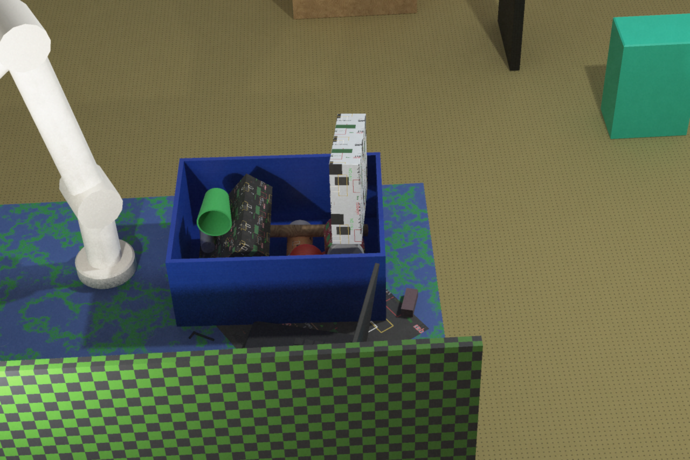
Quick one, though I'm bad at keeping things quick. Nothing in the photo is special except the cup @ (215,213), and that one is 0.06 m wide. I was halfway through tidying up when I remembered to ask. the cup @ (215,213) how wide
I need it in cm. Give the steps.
Actual size ~ 6.0 cm (your figure)
There's nothing to calculate: the width is 6.0 cm.
